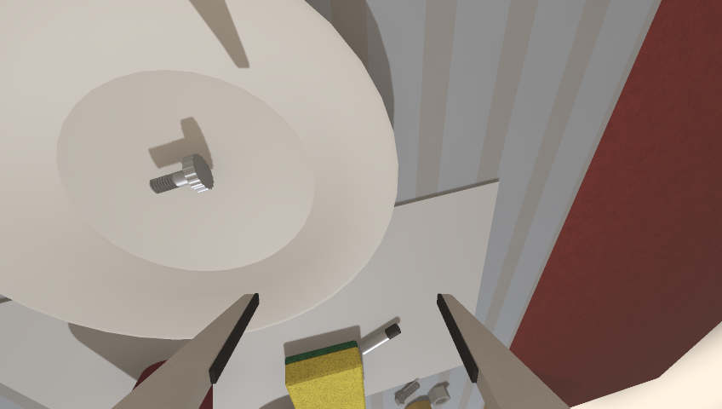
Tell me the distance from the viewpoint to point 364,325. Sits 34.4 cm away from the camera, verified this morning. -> It's 34.4 cm, as stated.
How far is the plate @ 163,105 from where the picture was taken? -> 16.7 cm.
